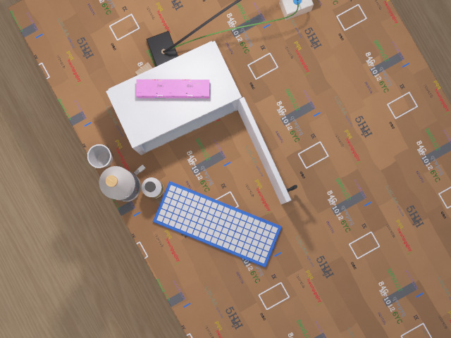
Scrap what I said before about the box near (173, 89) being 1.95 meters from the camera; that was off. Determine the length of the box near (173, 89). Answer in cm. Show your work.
Depth ≈ 213.8 cm
Edges: (136, 88), (209, 89)
Span in pixels = √((209 − 136)² + (89 − 88)²) = 73 px
Focal length ≈ 800 px
True span = depth × span in pixels / focal length = 213.8 × 73 / 800 = 19.5 cm
